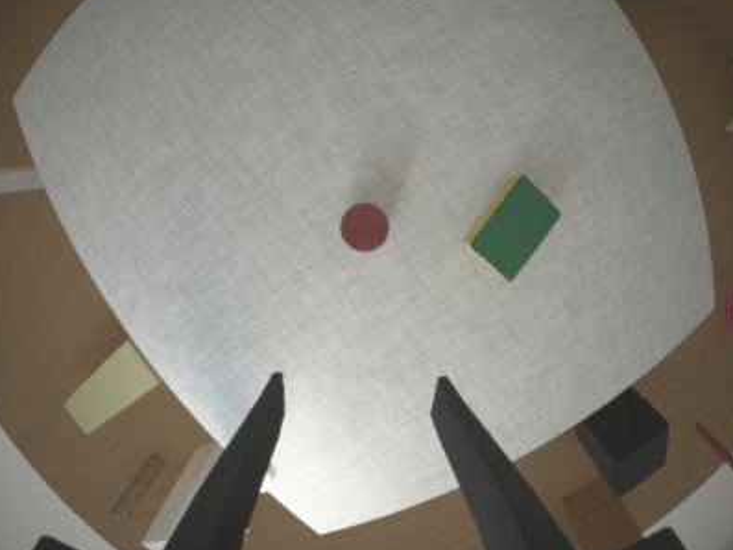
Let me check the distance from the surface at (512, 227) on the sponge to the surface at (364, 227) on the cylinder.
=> The direct distance between the surface at (512, 227) on the sponge and the surface at (364, 227) on the cylinder works out to 17.8 cm.
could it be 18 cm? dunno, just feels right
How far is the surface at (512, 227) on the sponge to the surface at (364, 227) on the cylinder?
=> Measured point to point, the surface at (512, 227) on the sponge and the surface at (364, 227) on the cylinder are 17.8 cm apart.
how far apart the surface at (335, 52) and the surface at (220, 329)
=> The direct distance between the surface at (335, 52) and the surface at (220, 329) works out to 41.2 cm.
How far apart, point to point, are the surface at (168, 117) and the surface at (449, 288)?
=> As the crow flies, the surface at (168, 117) to the surface at (449, 288) is 45.5 cm.
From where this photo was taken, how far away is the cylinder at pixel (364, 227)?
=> The distance between the lens and the cylinder at pixel (364, 227) is 36.9 cm.
